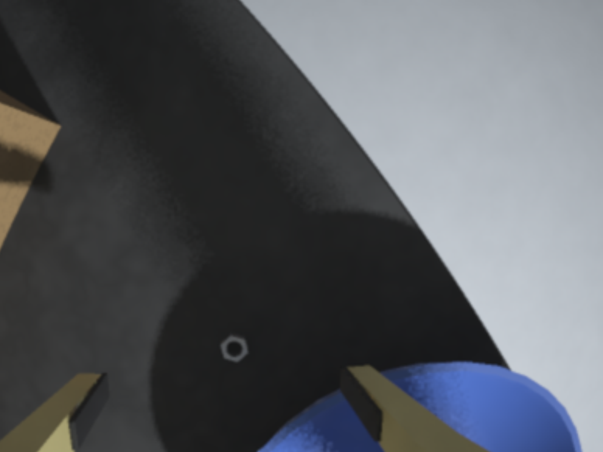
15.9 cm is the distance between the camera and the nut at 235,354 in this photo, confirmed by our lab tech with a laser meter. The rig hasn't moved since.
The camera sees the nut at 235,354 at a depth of 15.9 cm.
